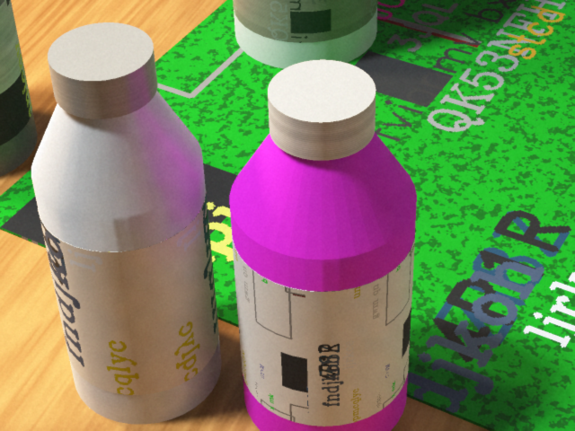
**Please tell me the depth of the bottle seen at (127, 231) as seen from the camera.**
0.365 m

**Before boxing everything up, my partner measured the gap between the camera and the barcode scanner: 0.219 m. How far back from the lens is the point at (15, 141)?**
0.523 m

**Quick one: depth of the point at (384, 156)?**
0.359 m

